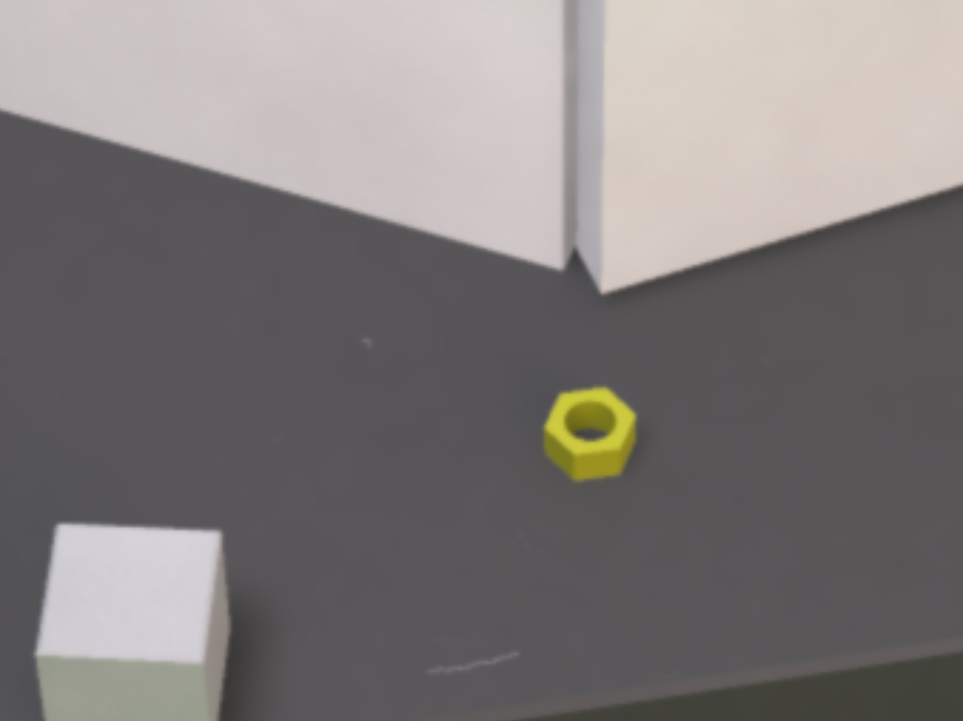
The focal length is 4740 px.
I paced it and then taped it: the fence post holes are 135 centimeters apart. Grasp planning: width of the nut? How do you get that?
Depth ≈ 94.8 cm
Edges: (545, 434), (633, 434)
Size in the image = 633 − 545 = 88 px
Real size = depth × size in the image ÷ focal length = 94.8 × 88 ÷ 4740 = 1.8 cm
